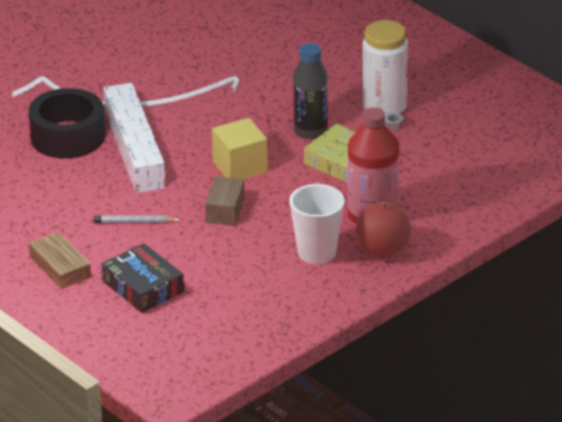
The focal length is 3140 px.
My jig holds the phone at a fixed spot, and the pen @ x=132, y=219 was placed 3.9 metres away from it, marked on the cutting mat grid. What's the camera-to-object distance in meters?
That's 3.9 metres.

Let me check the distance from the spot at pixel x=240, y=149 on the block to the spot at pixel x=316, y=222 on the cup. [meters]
It comes to 0.2 metres.

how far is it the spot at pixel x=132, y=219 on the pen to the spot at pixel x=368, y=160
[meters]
0.3 metres

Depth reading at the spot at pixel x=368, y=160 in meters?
Depth: 3.8 metres.

